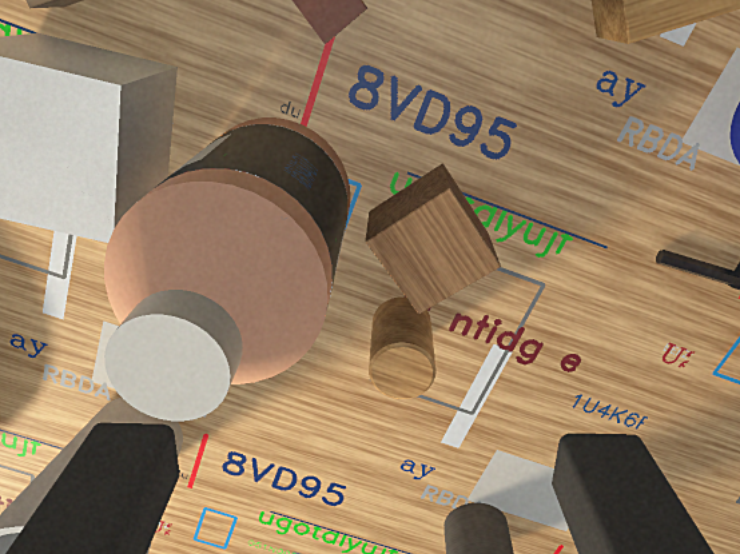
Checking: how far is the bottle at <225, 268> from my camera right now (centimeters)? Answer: Around 15.8 cm.
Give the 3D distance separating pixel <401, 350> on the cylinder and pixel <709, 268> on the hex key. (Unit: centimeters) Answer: Roughly 14.3 cm in a straight line.
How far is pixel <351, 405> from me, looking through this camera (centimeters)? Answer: I'd estimate 31.8 cm.
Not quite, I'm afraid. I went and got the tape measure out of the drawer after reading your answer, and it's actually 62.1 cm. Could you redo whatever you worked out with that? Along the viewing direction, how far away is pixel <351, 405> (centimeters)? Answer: No need to estimate: it's 62.1 cm.
